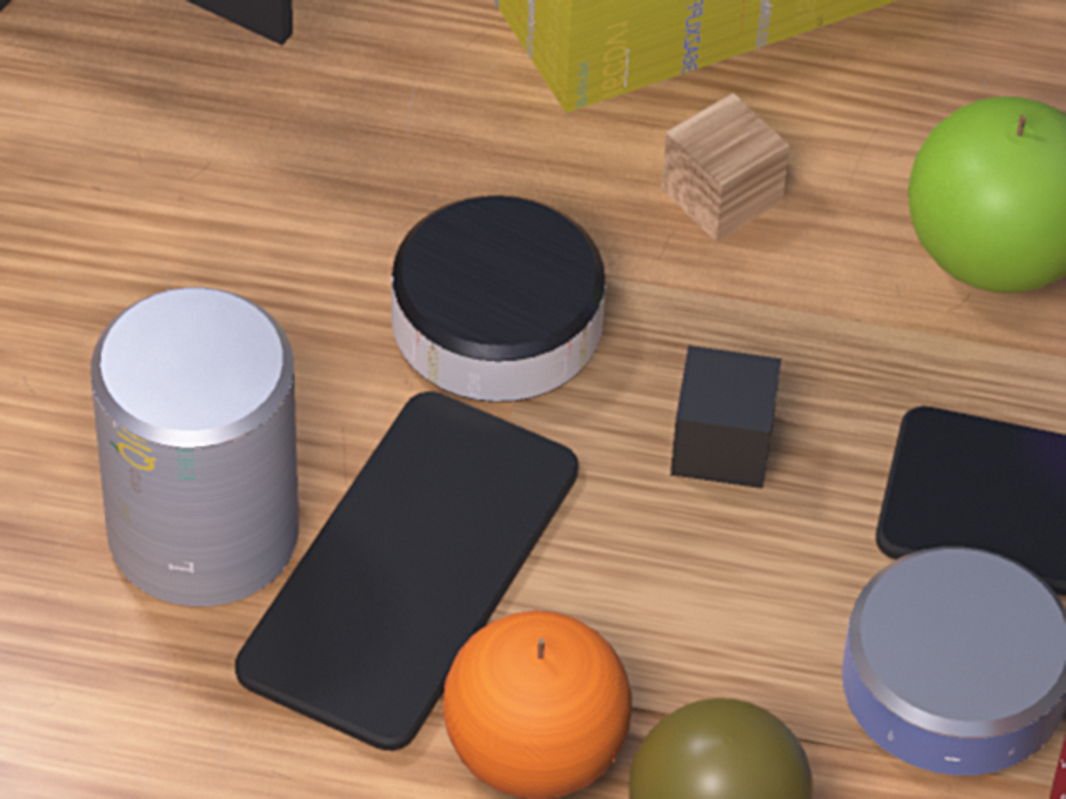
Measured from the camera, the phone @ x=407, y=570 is 1.46 m away.
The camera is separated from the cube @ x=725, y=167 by 1.56 m.
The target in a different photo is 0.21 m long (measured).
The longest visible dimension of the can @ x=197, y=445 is 0.13 m.
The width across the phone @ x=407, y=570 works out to 0.08 m.
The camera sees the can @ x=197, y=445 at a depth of 1.38 m.
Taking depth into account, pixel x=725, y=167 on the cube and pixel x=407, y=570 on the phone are 0.22 m apart.
